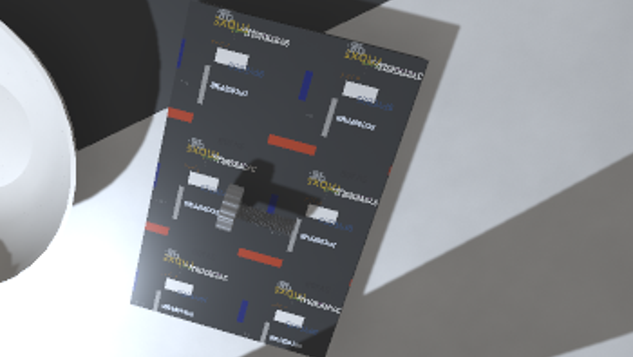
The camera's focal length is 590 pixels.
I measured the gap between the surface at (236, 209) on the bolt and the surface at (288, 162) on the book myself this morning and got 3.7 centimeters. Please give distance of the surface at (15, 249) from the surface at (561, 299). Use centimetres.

29.6 centimeters

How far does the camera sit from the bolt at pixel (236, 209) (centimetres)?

28.1 centimeters

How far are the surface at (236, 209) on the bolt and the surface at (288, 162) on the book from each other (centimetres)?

3.7 centimeters

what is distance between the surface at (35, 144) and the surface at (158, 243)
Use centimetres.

8.9 centimeters

